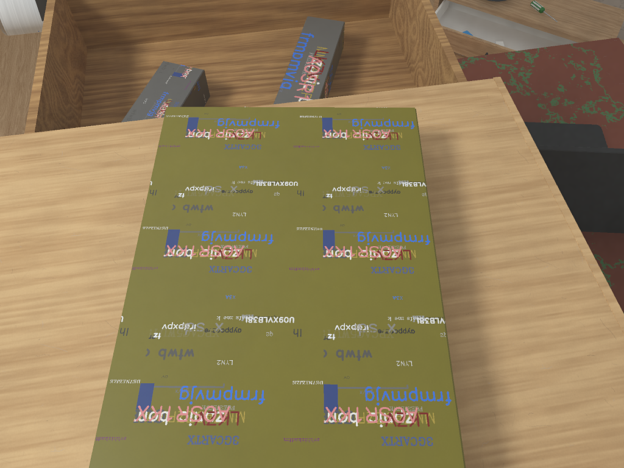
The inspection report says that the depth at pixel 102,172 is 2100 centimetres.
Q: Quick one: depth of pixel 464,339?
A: about 30 centimetres
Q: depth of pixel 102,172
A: It looks closer to 37 centimetres, so I'd double-check that 2100 centimetres.
